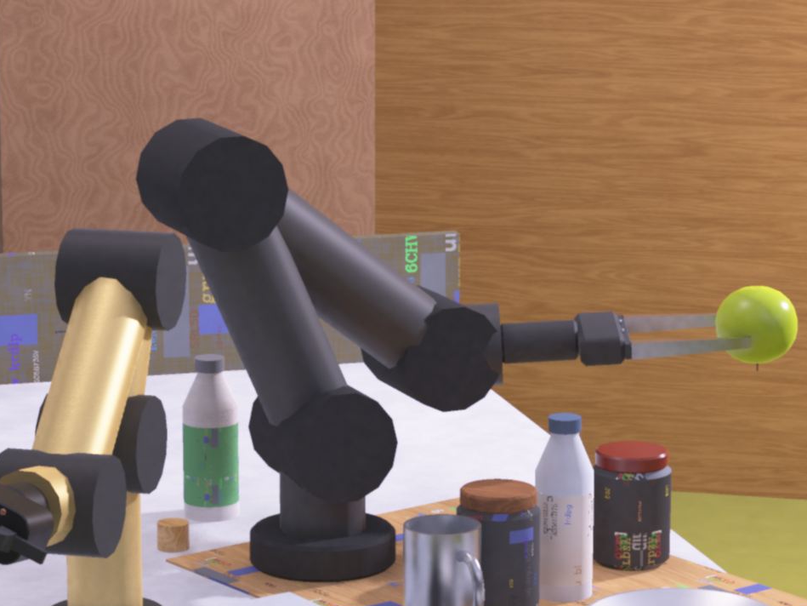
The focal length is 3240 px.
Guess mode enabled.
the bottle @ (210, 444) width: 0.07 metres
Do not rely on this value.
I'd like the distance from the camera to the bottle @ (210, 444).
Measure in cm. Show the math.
Real size: about 5.5 cm
Opposite edges: (183, 438), (238, 437)
Size in the image = sqrt((238 - 183)^2 + (438 - 437)^2) = 55 px
Distance from the camera = focal length * real size / size in the image = 3240 * 5.5 / 55 = 324.0 cm
